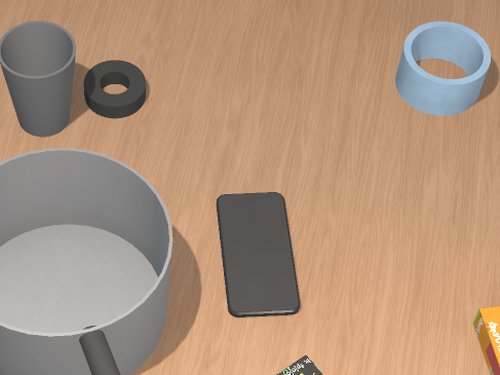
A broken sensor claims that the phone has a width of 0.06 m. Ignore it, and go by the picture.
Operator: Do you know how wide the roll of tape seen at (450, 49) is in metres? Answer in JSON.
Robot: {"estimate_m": 0.089}
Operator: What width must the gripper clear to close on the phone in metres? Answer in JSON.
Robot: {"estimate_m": 0.07}
